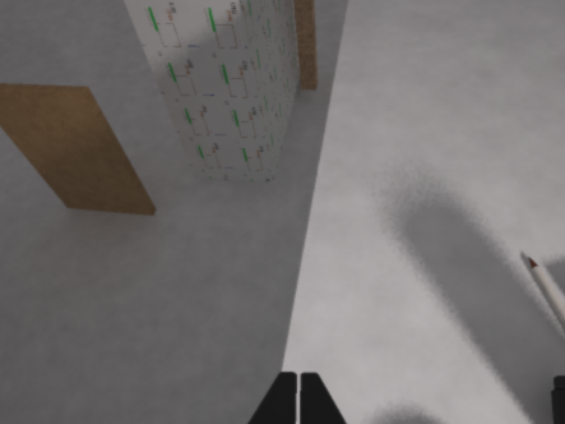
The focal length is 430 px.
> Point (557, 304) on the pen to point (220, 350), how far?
roughly 1.153m
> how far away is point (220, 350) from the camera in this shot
roughly 1.4m
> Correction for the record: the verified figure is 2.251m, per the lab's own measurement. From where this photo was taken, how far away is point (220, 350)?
2.251m
